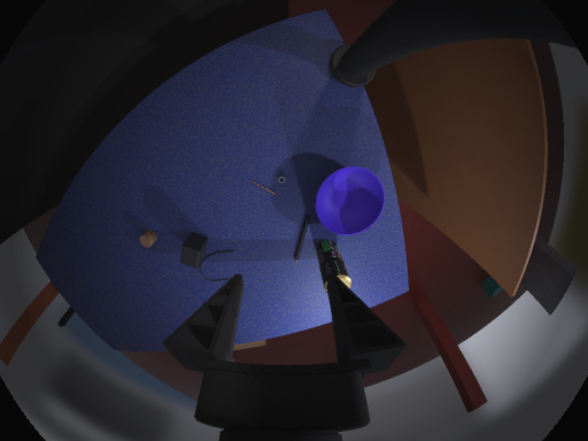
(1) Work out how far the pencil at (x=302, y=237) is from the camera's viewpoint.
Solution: It's about 18.1 inches away.
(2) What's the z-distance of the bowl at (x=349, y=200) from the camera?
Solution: I'd say 17 inches.
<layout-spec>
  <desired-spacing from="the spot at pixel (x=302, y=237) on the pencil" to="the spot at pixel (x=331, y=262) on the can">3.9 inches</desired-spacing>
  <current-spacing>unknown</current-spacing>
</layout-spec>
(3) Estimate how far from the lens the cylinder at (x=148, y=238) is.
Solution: Around 16.6 inches.
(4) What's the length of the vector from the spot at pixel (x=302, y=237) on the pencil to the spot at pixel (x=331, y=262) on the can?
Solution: Close to 3.8 inches.
